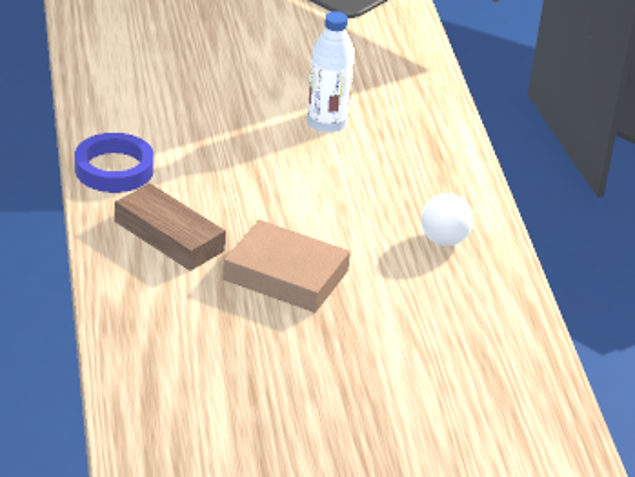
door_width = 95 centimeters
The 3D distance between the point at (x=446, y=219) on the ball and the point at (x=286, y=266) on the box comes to 22 centimeters.
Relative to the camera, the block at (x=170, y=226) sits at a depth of 235 centimeters.
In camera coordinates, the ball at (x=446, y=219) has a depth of 237 centimeters.
